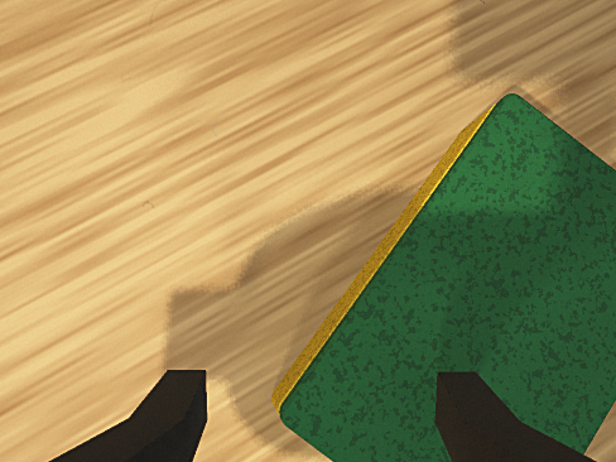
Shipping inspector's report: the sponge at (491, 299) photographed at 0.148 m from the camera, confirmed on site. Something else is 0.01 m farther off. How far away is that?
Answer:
0.158 m
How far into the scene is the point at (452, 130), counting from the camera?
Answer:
~0.189 m
